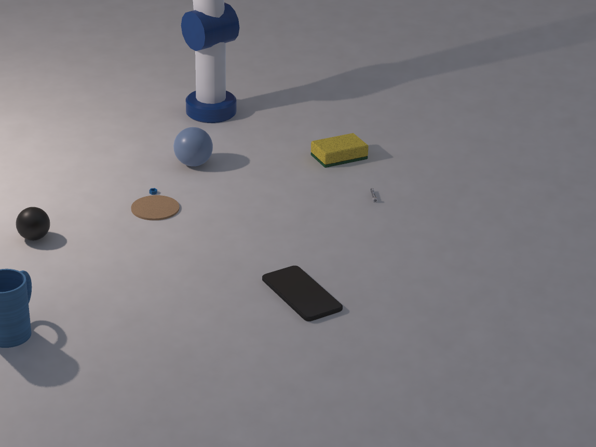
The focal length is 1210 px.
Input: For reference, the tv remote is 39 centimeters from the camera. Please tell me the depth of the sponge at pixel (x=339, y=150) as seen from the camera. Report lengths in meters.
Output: Somewhere near 2.31 m.
